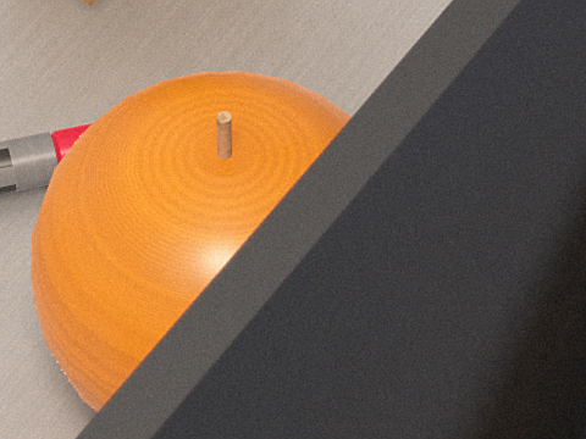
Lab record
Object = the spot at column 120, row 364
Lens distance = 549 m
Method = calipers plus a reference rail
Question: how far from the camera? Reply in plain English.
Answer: I think there's been a mix-up: it looks like 549 millimeters, not 549 m.

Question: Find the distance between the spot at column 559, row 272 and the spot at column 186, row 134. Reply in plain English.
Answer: Estimated: 131 millimeters.

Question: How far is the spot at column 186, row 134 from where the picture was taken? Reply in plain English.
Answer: Close to 552 millimeters.

